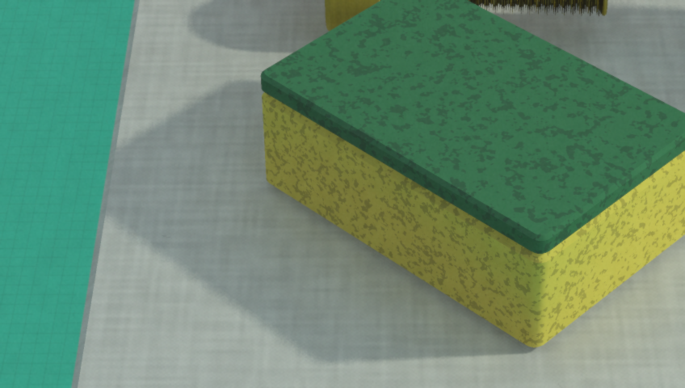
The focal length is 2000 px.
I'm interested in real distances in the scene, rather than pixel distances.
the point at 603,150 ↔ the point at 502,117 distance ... 2.8 cm
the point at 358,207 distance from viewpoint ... 52.2 cm
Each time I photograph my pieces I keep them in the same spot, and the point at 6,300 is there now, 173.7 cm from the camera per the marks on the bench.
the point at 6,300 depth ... 173.7 cm
